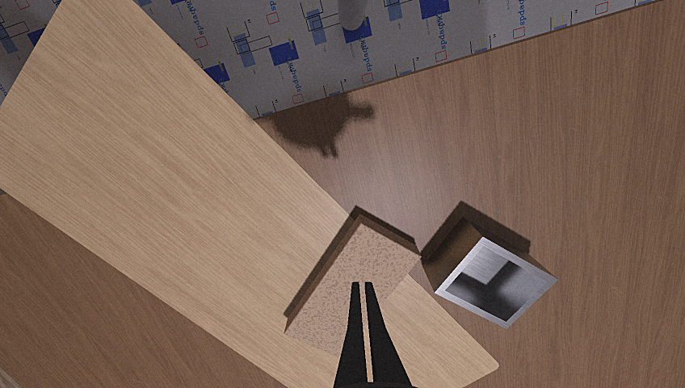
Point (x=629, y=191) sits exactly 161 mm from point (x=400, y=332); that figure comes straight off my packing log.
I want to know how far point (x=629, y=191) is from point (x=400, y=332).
161 mm
